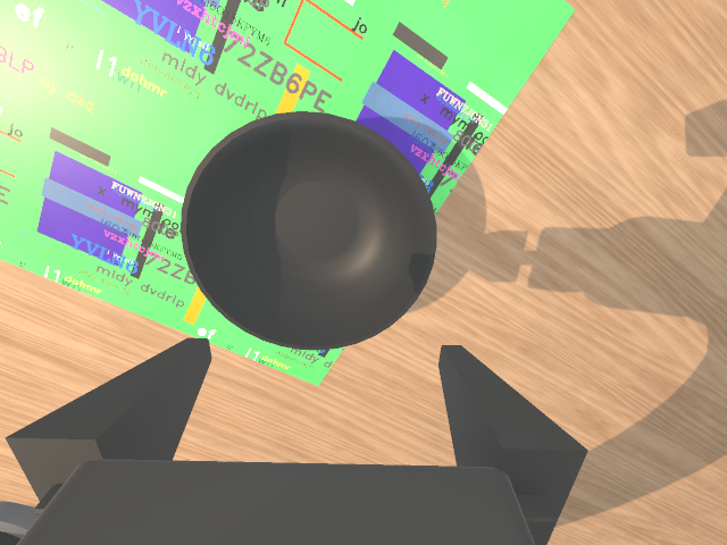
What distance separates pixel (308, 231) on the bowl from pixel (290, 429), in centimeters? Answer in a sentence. The straight-line distance between pixel (308, 231) on the bowl and pixel (290, 429) is 20.1cm.
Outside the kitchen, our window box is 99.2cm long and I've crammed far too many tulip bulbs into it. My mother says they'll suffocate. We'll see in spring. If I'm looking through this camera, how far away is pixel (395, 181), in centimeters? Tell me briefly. The distance from the camera to pixel (395, 181) is 21.8cm.
